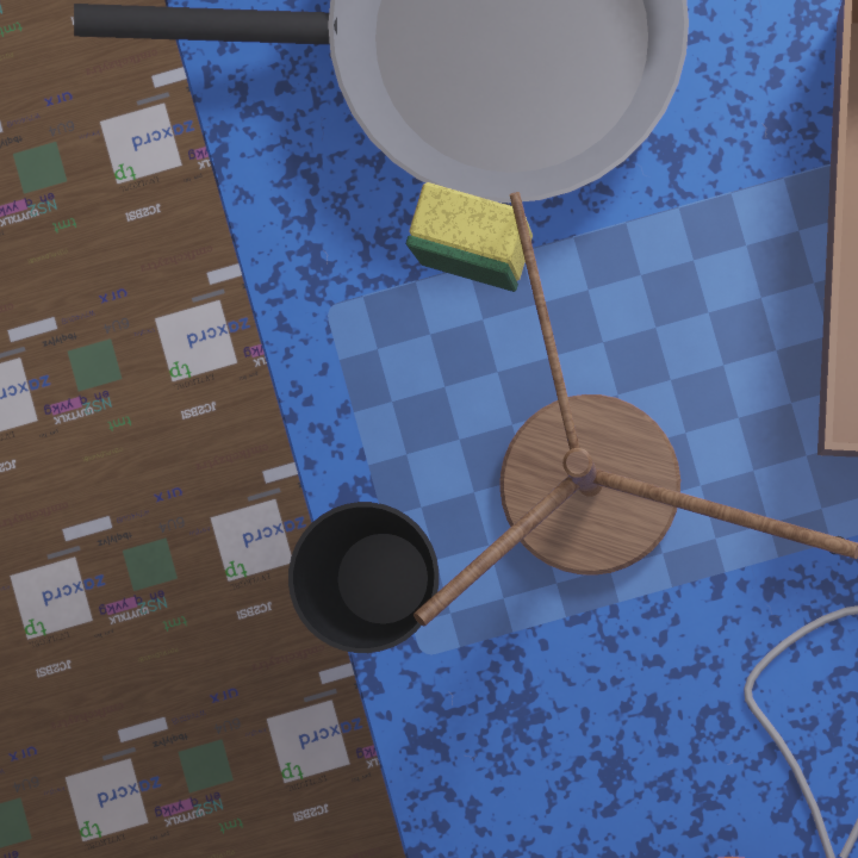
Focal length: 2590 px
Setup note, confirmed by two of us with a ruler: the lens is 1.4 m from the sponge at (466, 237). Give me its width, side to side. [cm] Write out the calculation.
Distance from the camera ~ 140.0 cm (your figure)
Opposite edges: (413, 220), (522, 251)
Apparent size = sqrt((522 - 413)**2 + (251 - 220)**2) = 113 px
True size = distance from the camera * apparent size / focal length = 140.0 * 113 / 2590 = 6.1 cm
